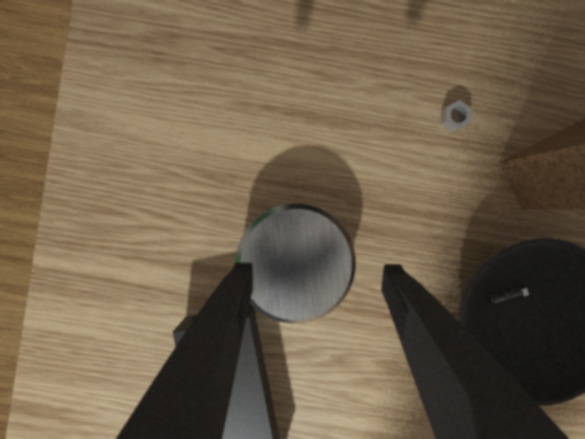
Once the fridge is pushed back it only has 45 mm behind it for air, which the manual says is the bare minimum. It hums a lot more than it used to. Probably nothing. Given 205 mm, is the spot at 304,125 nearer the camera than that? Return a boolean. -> false
